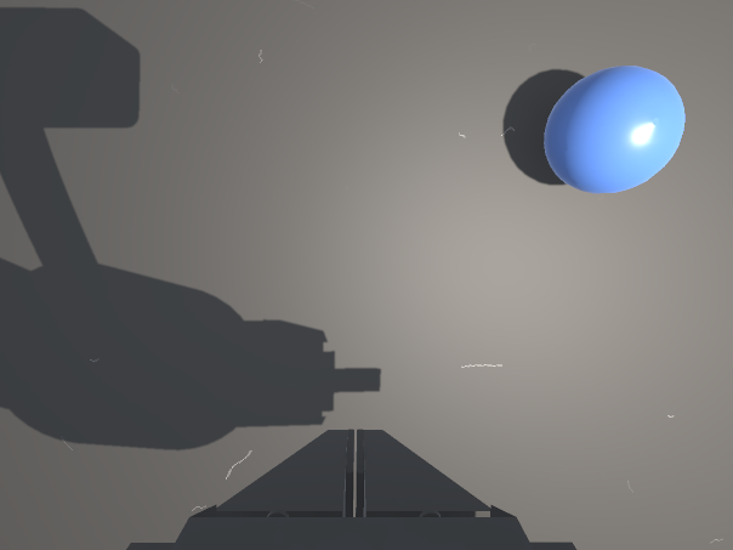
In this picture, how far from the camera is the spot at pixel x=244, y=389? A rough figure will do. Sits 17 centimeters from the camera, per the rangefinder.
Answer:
It's 17 centimeters away.
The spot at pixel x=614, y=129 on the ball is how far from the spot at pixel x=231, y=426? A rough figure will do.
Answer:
Straight line: 18 centimeters.
